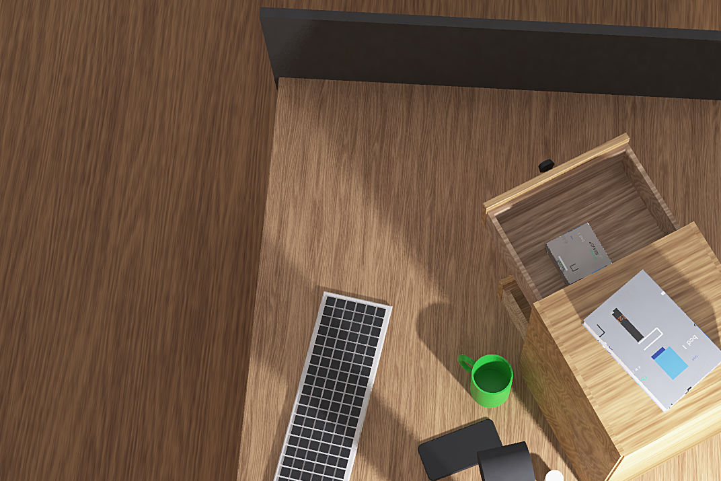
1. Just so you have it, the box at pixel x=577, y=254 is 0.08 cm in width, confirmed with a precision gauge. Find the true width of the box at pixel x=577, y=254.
About 0.08 metres, going by the photo. Is 0.08 cm a typo?
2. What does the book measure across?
Maybe 0.13 metres.
